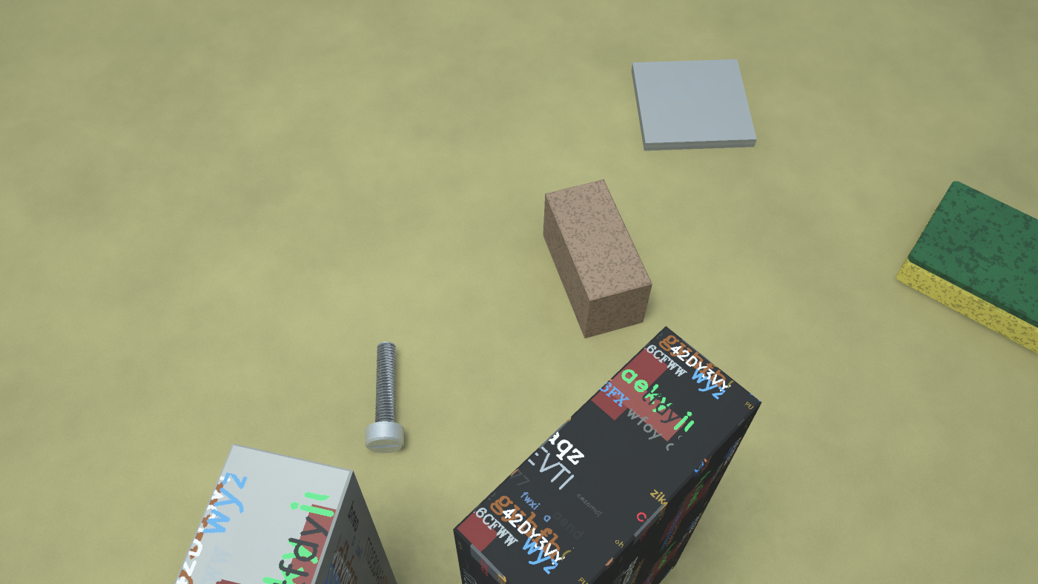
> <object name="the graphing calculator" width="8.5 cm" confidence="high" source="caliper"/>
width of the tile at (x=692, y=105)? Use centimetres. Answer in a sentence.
The span of the tile at (x=692, y=105) from edge to edge is 7 cm.
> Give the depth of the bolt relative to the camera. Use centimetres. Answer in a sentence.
The distance from the camera to the bolt is 45.6 cm.
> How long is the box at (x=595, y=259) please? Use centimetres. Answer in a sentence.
The longest visible dimension of the box at (x=595, y=259) is 8 cm.
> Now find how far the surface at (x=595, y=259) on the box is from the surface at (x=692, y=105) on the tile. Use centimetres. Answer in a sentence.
From the surface at (x=692, y=105) on the tile to the surface at (x=595, y=259) on the box it is 15.8 cm.
